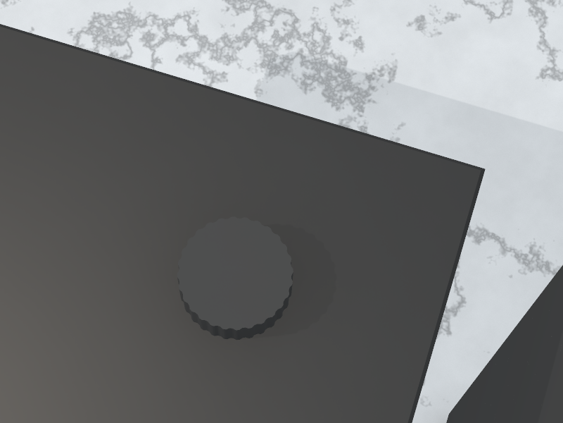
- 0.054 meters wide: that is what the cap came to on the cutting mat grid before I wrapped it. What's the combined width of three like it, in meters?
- 0.162 meters
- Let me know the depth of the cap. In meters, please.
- Around 0.799 meters
